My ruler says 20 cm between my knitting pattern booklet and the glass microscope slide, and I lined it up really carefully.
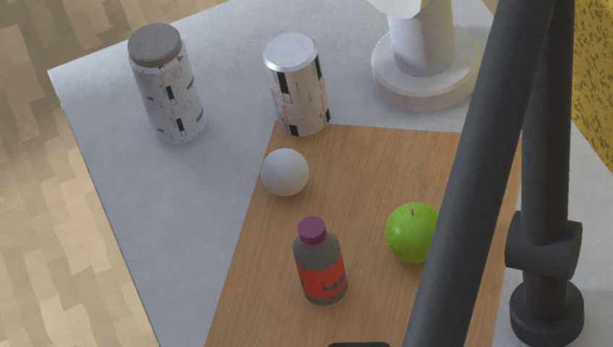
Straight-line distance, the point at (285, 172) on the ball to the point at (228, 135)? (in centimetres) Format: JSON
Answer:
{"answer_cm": 15}
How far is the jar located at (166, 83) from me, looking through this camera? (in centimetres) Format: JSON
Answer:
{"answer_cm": 176}
